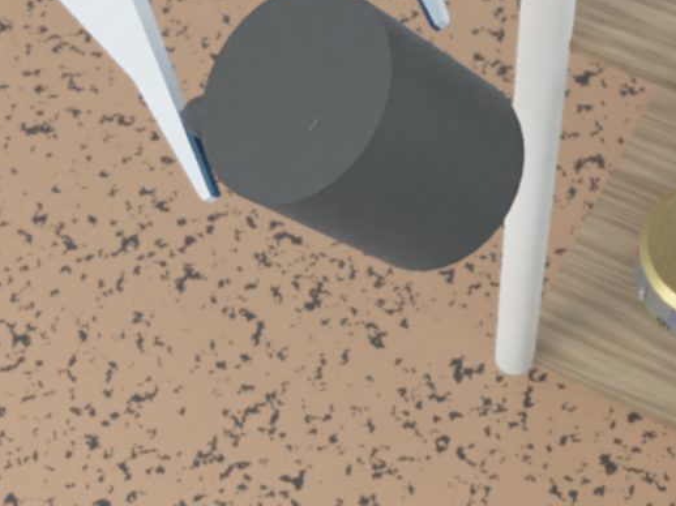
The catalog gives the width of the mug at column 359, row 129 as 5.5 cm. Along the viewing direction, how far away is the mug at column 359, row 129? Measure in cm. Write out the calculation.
Real size ≈ 5.5 cm (your figure)
Edges: (301, 225), (425, 40)
Size in the image = √((425 − 301)² + (225 − 40)²) = 223 px
Focal length ≈ 1680 px
Depth = focal length × real size ÷ size in the image = 1680 × 5.5 ÷ 223 = 41.4 cm
